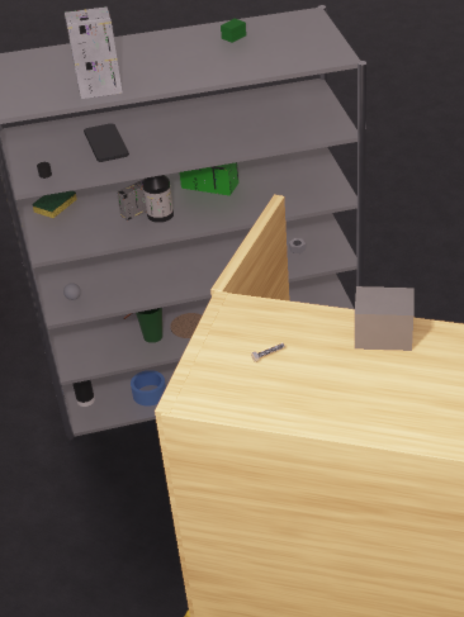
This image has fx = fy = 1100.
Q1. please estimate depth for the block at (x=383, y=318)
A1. 114.8 cm

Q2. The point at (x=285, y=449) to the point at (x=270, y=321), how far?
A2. 18.1 cm

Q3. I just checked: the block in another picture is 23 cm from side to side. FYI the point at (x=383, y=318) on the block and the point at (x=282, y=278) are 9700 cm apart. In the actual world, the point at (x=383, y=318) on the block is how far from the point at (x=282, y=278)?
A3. 9700 cm can't be right. It looks like about 34.7 cm.

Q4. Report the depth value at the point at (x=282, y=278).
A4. 147.9 cm

